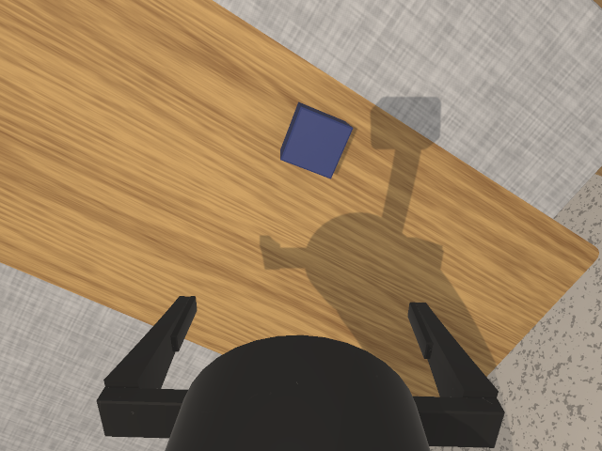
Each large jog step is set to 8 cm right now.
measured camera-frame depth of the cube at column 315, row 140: 24 cm
